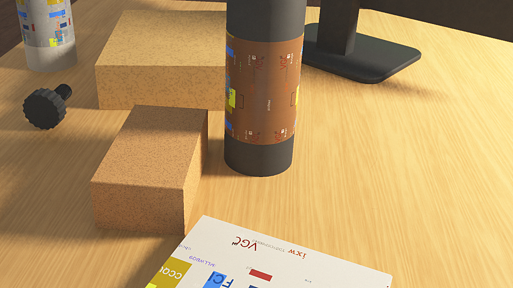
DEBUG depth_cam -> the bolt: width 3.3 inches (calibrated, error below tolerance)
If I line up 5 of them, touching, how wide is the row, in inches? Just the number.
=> 16.5
